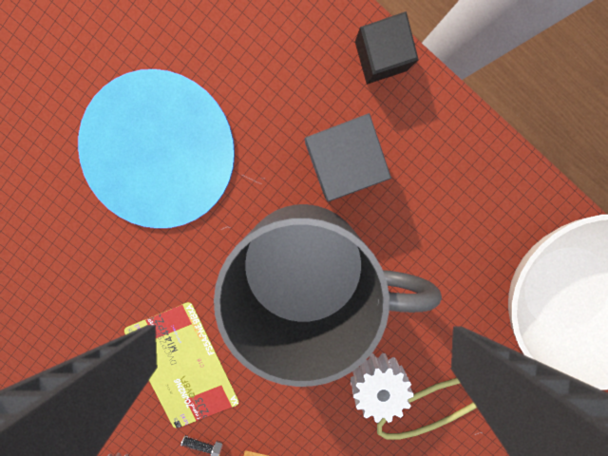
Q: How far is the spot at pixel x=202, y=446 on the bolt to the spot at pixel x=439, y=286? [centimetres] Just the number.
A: 20.7
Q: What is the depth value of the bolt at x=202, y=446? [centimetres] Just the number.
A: 27.2
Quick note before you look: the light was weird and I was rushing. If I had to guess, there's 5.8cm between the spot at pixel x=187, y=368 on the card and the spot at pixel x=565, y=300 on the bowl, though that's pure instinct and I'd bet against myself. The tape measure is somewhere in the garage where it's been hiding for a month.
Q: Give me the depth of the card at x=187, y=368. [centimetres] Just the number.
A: 27.1
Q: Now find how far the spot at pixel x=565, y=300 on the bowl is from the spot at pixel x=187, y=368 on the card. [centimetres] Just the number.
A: 27.3
